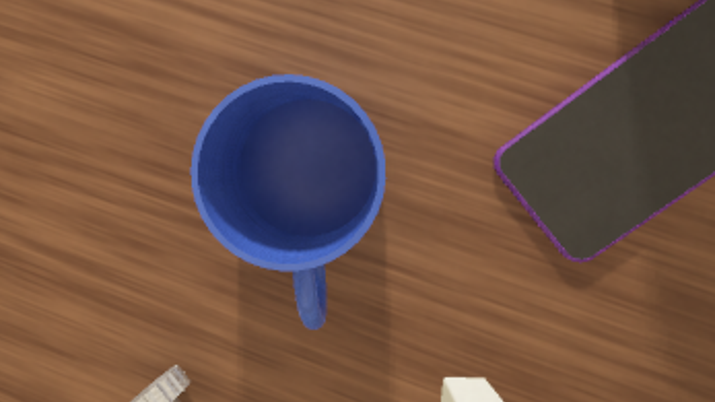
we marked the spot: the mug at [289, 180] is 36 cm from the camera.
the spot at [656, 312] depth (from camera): 36.7 cm
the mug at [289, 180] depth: 36 cm
